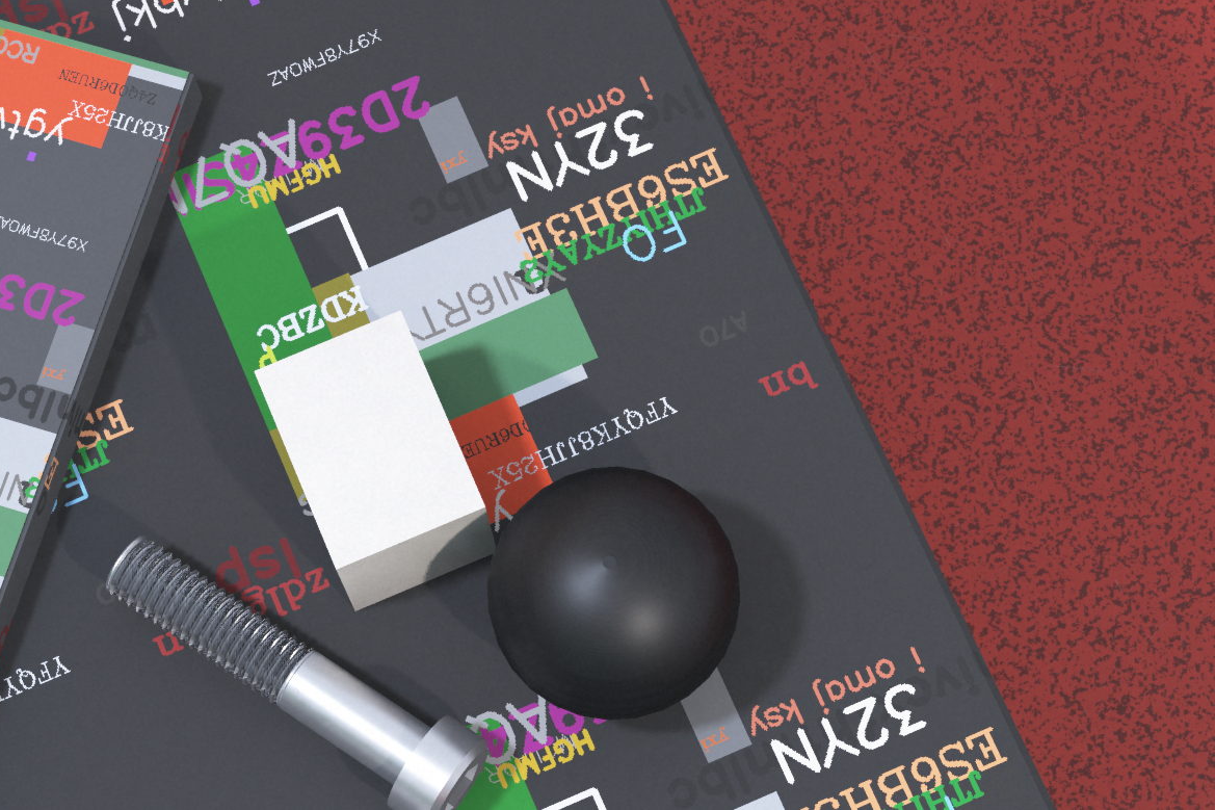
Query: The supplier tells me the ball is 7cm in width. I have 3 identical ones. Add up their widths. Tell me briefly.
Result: That would be 21cm.
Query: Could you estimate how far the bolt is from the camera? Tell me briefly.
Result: It's 98.1cm away.
